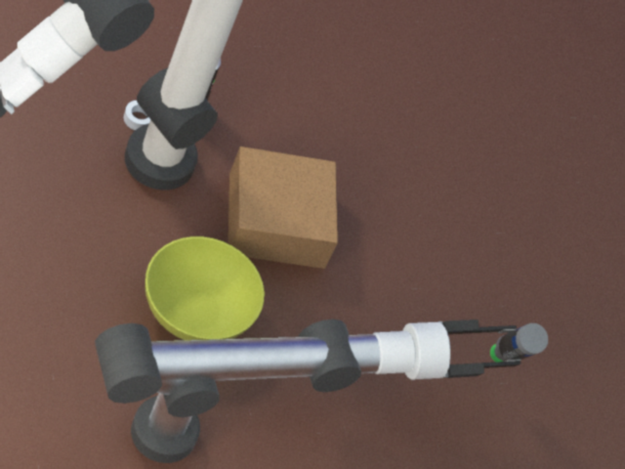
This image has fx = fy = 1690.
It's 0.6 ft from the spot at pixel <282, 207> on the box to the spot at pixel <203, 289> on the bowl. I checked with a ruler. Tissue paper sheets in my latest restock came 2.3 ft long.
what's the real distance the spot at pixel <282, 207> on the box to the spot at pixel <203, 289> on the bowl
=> 0.6 ft
